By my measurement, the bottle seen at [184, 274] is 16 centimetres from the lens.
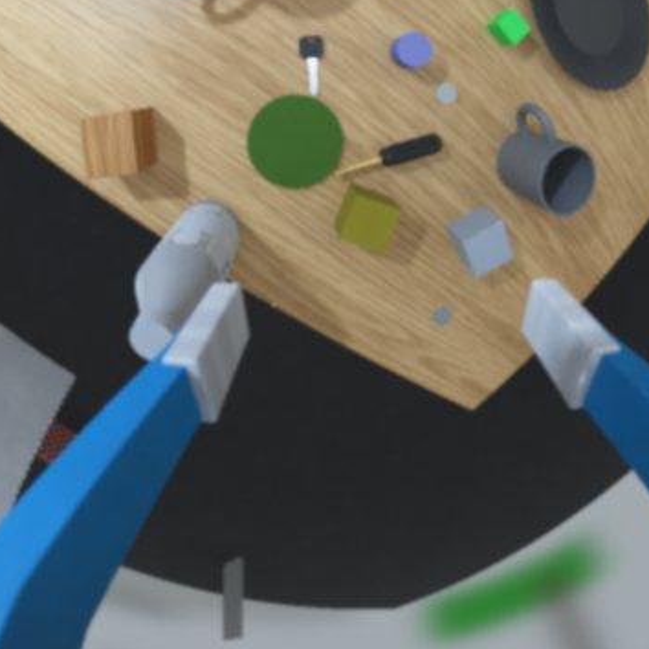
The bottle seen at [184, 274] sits 16 centimetres from the camera.
